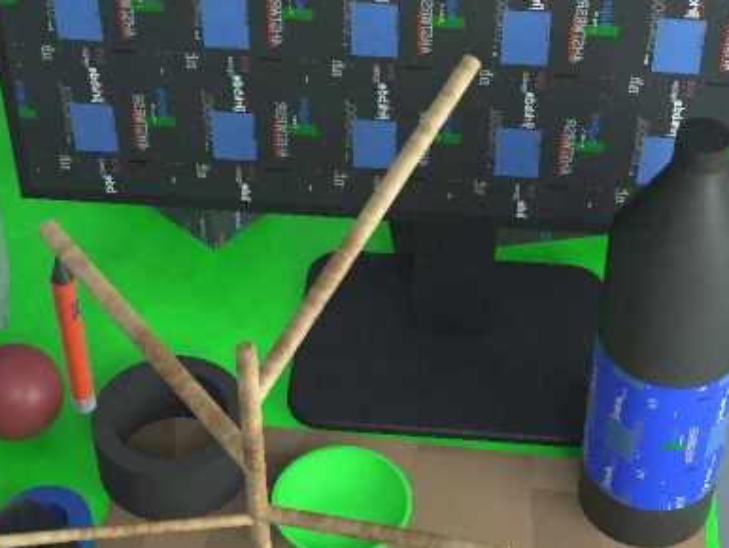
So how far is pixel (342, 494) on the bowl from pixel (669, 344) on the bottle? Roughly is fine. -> Around 27 cm.
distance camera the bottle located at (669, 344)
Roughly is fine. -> Around 99 cm.
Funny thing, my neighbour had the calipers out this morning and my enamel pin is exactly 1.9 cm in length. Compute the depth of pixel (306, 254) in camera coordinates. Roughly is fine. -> Around 132 cm.
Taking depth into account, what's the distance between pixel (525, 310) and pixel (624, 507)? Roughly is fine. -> Around 21 cm.
